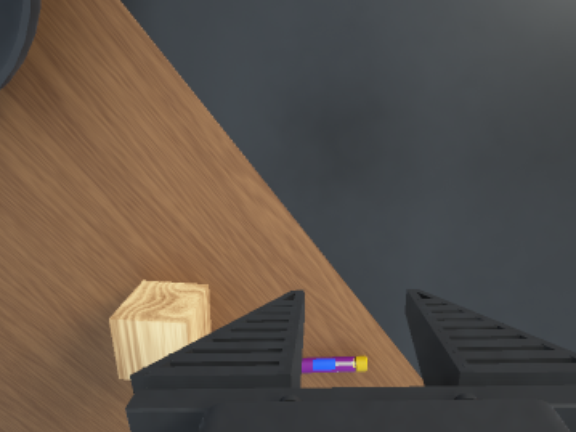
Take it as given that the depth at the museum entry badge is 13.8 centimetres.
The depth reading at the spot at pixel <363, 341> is 25.8 centimetres.
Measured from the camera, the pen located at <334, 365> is 25.6 centimetres away.
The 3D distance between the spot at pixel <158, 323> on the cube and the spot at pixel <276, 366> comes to 15.4 centimetres.
